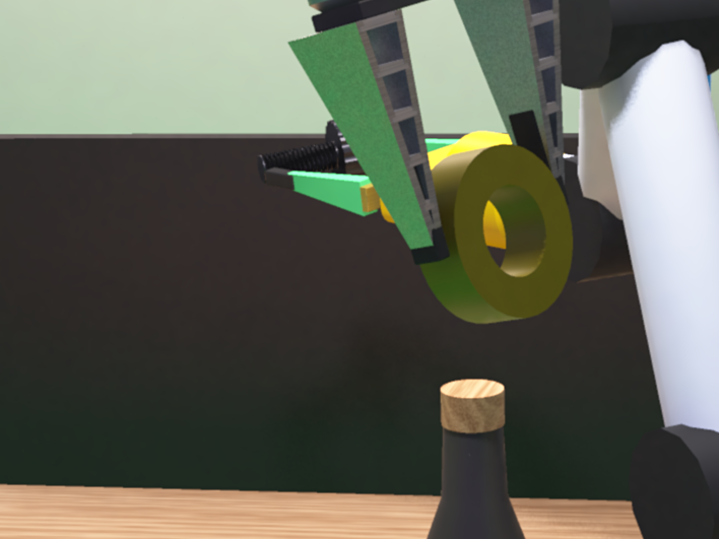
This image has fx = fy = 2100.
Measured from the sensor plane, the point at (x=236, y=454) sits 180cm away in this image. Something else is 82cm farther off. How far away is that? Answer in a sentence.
Going by the figure you gave, it's 262cm.
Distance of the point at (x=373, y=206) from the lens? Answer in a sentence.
The distance between the lens and the point at (x=373, y=206) is 139cm.
